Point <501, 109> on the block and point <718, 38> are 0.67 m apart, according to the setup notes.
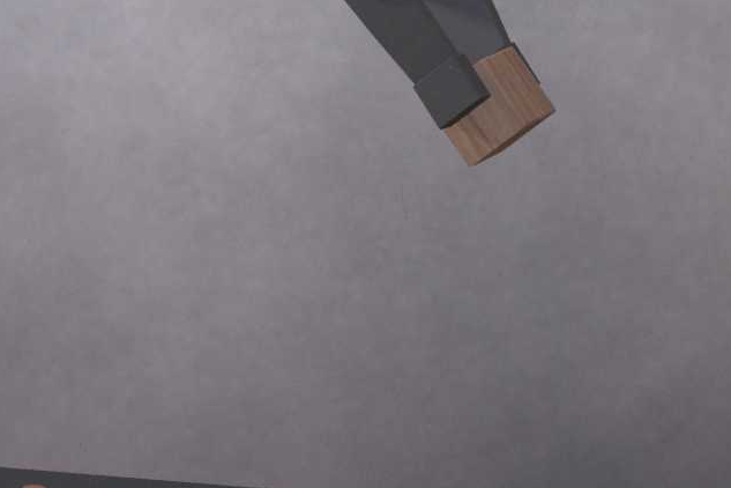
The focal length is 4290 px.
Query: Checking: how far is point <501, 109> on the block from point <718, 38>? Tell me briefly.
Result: Straight-line distance, point <501, 109> on the block to point <718, 38>: 0.67 m.
